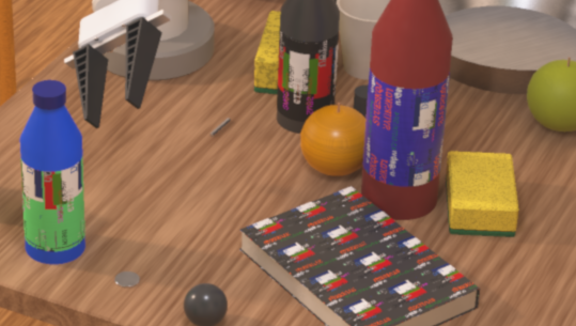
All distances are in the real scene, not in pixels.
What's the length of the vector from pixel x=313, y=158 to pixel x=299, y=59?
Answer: Somewhere around 11 cm.
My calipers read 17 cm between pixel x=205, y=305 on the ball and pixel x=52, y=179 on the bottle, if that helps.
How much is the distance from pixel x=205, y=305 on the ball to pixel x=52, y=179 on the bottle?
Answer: The answer is 17 cm.
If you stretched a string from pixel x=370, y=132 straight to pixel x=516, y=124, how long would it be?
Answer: Straight line: 23 cm.
